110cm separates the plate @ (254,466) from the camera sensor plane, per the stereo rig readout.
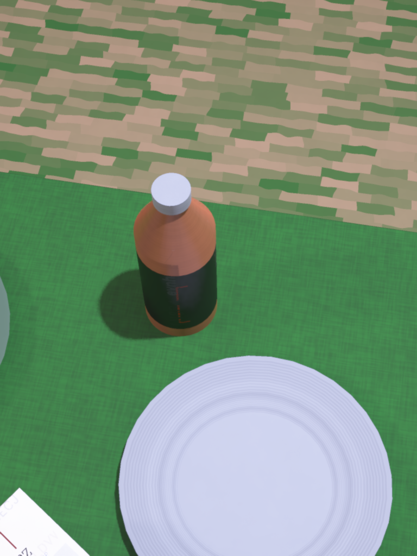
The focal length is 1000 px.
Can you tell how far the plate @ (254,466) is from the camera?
110cm
